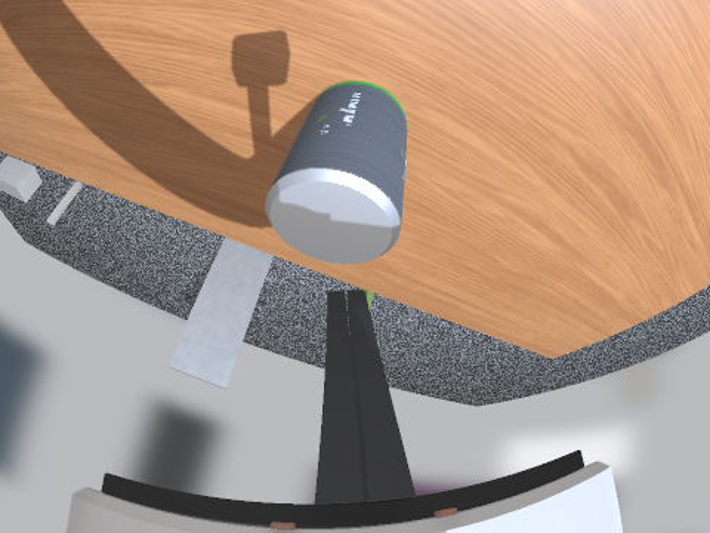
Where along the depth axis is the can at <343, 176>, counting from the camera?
roughly 5.3 inches
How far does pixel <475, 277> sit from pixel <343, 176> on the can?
roughly 11.1 inches
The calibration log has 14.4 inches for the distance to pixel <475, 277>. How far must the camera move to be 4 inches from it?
10.4 inches
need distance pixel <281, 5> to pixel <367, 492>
roughly 9.5 inches
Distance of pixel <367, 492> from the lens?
roughly 2.1 inches
